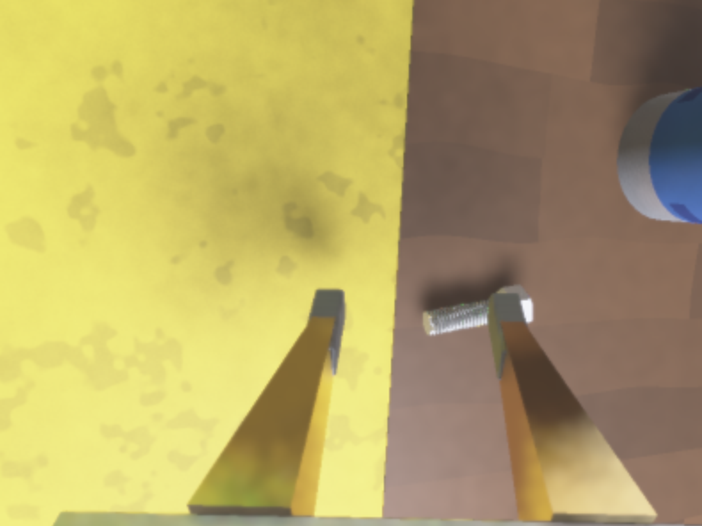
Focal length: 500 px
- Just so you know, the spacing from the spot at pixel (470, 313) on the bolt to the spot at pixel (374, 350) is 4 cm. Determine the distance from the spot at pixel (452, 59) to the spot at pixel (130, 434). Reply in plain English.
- Straight line: 17.6 cm.
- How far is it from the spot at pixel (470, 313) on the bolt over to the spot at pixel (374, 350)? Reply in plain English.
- Based on your figure, 4 cm.
